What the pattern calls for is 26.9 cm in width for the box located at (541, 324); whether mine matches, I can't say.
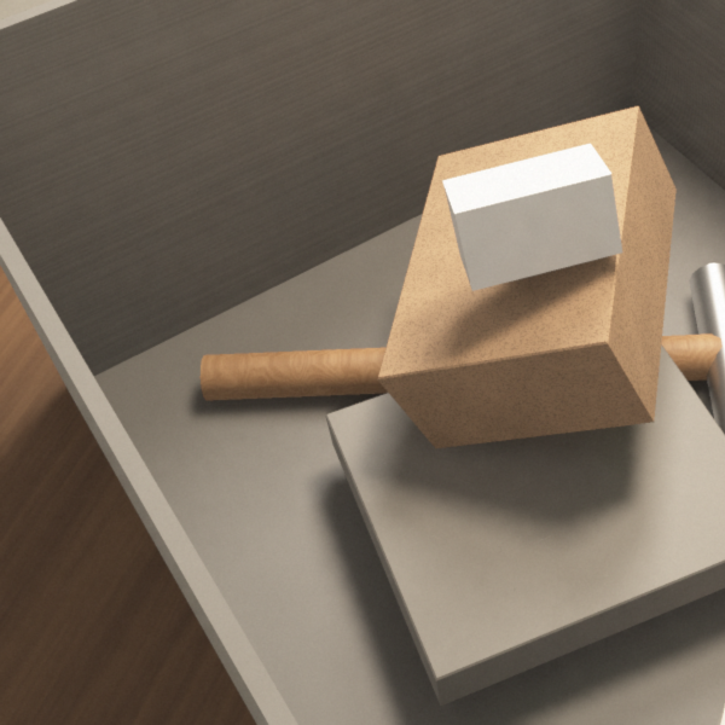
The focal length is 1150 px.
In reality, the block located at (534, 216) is 6.6 cm wide.
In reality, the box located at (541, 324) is 12.2 cm wide.
